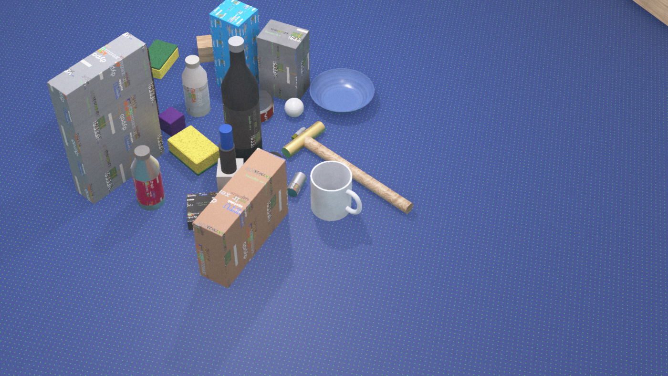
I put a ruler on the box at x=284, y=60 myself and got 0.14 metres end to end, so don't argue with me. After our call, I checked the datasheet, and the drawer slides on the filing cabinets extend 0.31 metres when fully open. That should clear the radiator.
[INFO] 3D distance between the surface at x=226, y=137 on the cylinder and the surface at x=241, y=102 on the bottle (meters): 0.07
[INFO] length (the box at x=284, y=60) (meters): 0.14
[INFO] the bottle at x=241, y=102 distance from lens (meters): 1.59
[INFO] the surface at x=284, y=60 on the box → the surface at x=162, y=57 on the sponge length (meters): 0.25
